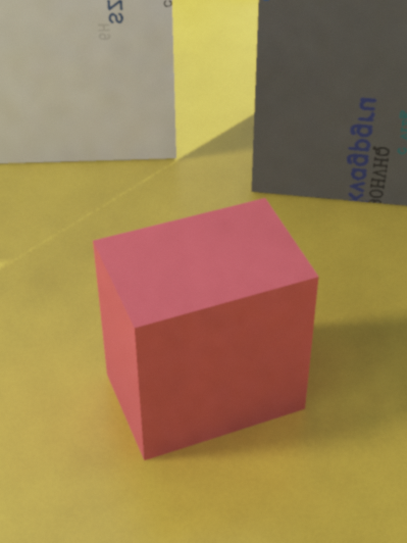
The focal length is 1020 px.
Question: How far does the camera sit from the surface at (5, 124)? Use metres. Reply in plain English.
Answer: The camera is separated from the surface at (5, 124) by 0.323m.

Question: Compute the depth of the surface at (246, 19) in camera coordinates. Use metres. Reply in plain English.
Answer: The depth of the surface at (246, 19) is 0.402m.

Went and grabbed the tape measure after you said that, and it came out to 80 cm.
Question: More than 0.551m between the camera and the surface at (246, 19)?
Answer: yes

